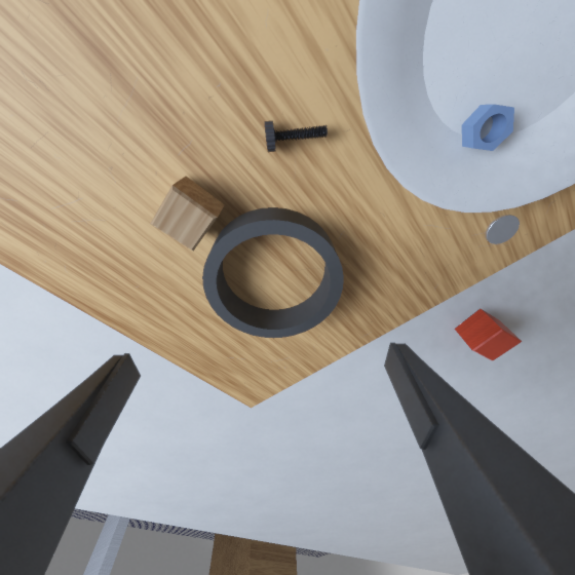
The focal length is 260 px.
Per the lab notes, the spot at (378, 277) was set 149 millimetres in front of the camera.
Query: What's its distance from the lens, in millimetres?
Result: From what you told me, 149 millimetres.
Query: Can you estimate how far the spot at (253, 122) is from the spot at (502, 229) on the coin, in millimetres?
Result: Straight line: 134 millimetres.
